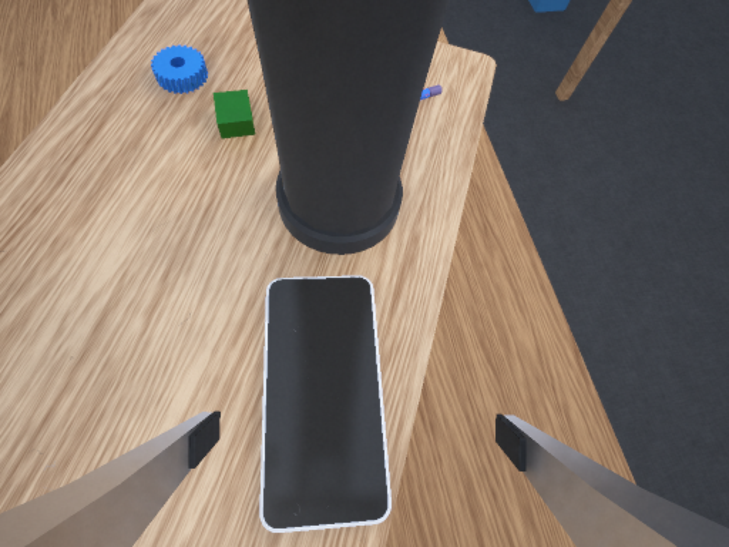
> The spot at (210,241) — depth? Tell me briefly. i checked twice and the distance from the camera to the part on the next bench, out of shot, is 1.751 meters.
Maybe 0.296 meters.
